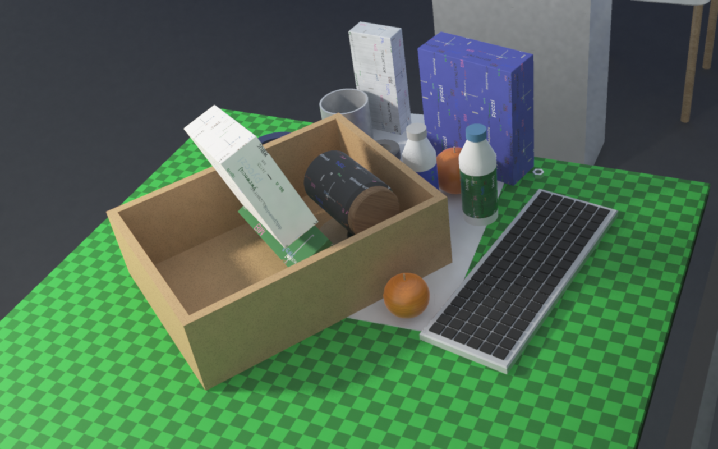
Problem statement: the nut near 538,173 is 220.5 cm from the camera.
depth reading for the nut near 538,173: 220.5 cm.
